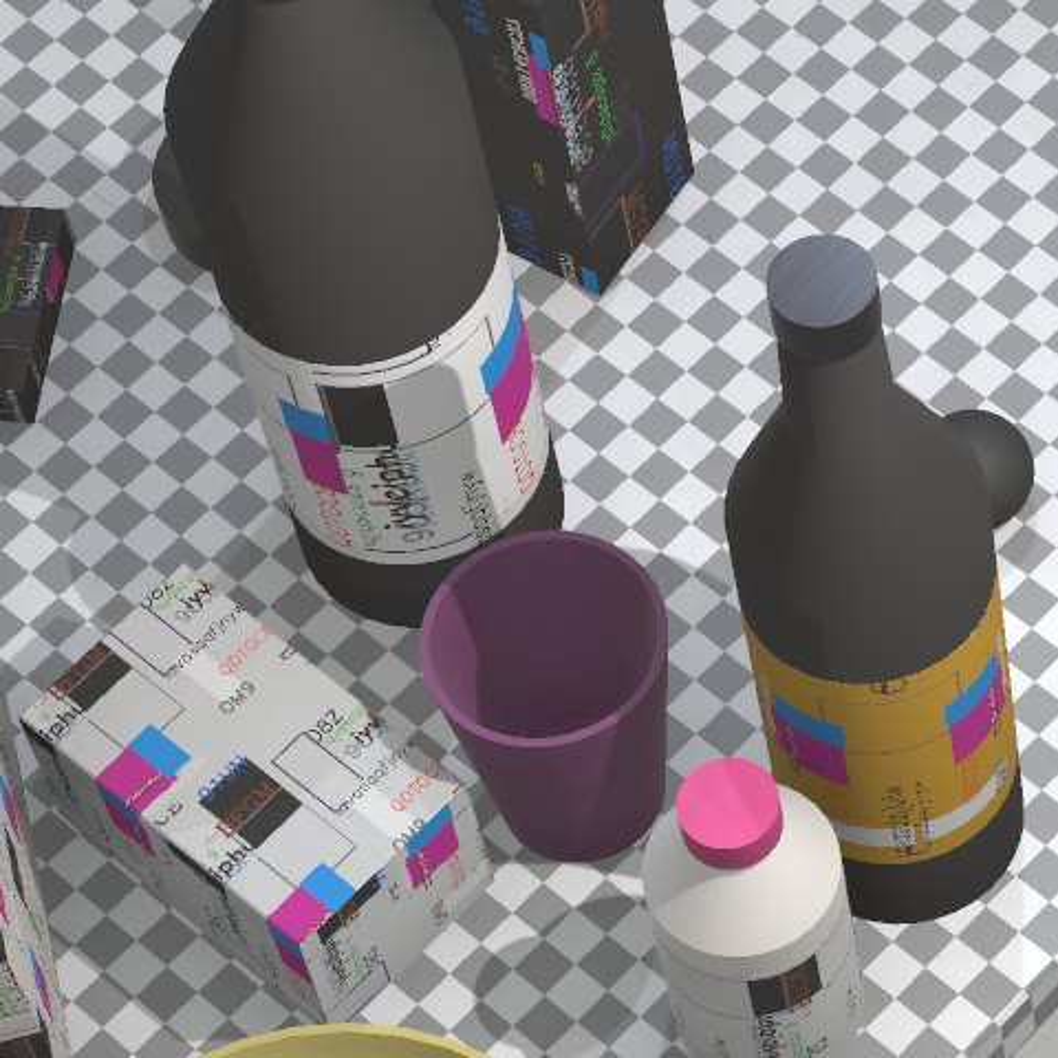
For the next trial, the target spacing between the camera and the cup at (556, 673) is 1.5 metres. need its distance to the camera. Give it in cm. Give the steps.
True size ≈ 7.1 cm
Edges: (435, 697), (666, 697)
Apparent size = 666 - 435 = 231 px
Focal length ≈ 5410 px
Distance from the camera = focal length × true size / apparent size = 5410 × 7.1 / 231 = 166.3 cm
